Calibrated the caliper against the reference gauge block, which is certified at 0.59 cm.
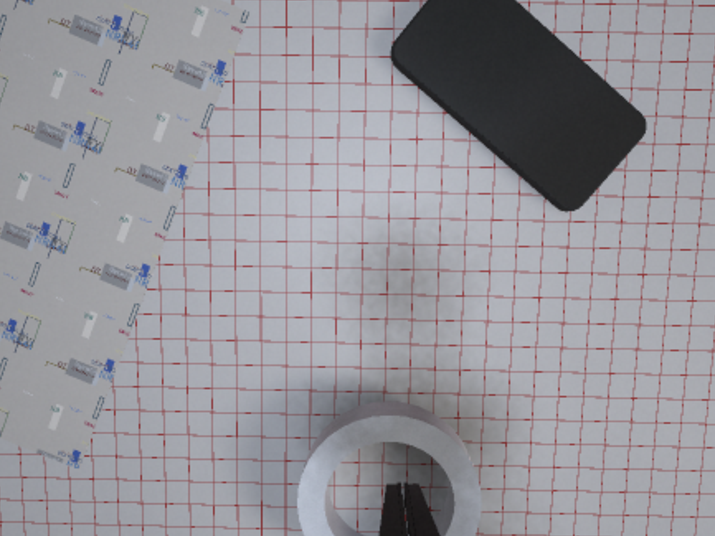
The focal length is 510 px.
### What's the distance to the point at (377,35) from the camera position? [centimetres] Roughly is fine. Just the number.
30

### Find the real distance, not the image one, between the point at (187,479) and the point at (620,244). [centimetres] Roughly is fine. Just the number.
30

